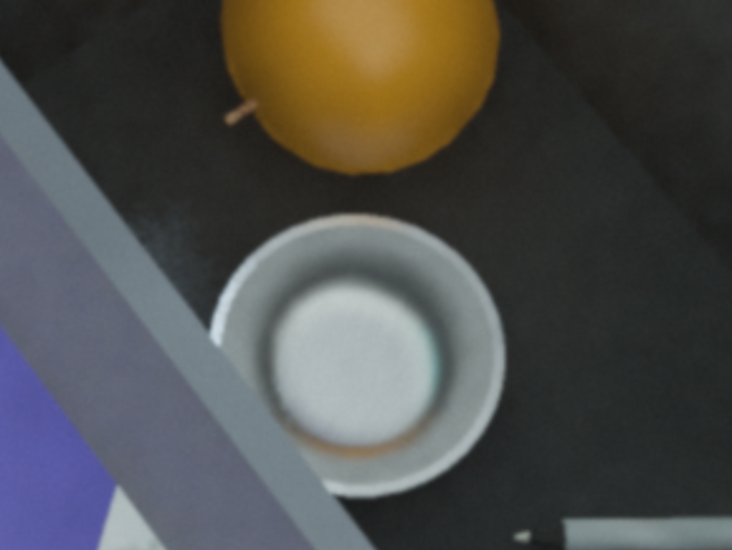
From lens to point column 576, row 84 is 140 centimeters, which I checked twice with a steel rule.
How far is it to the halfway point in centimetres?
It works out to 70 centimeters.
